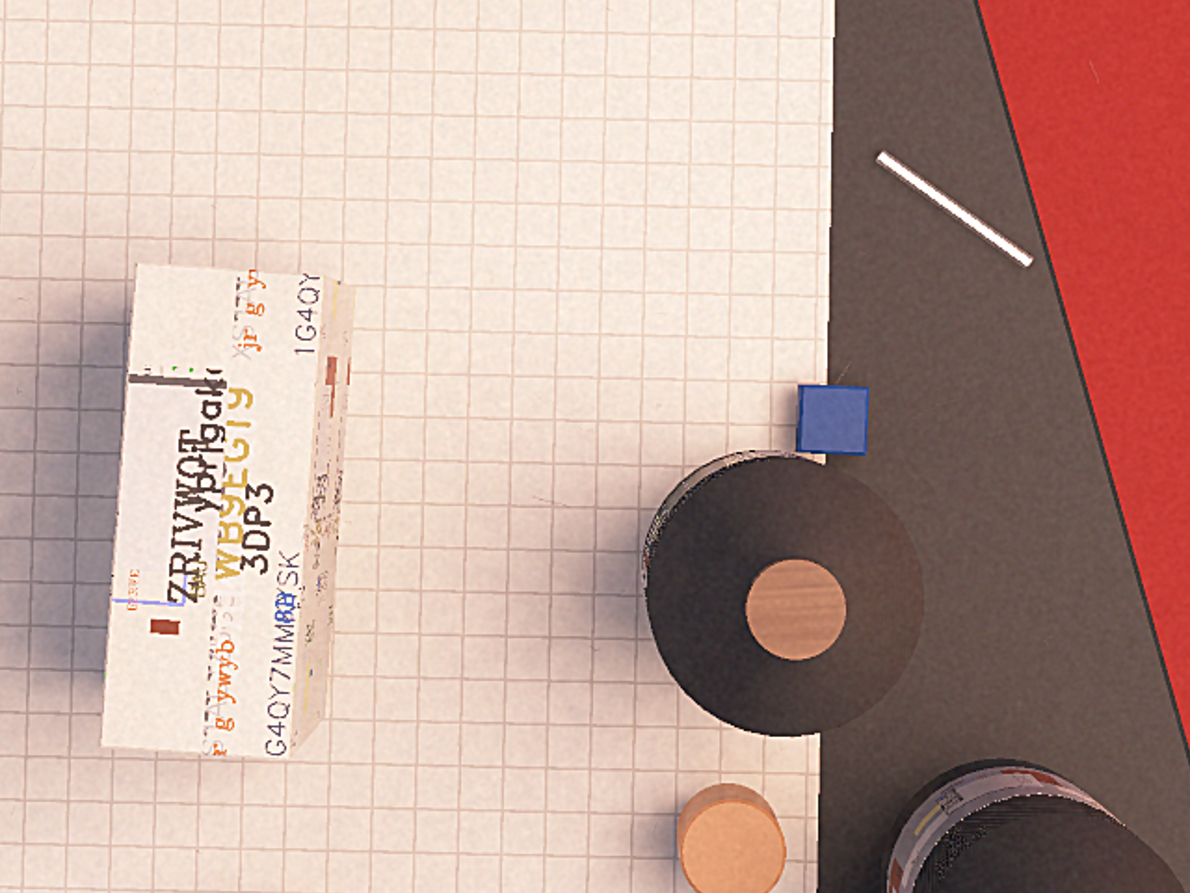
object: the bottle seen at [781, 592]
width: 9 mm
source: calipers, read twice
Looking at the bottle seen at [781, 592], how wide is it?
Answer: Roughly 9 centimeters. The 9 mm figure must have the wrong number or unit.
